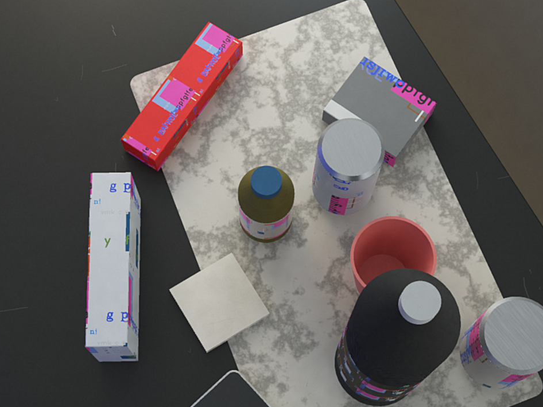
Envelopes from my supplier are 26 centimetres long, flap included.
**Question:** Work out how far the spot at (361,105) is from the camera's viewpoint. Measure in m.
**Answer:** 1.137 m

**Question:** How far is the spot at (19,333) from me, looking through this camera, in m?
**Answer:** 1.091 m

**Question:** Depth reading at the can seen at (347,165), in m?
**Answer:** 1.02 m

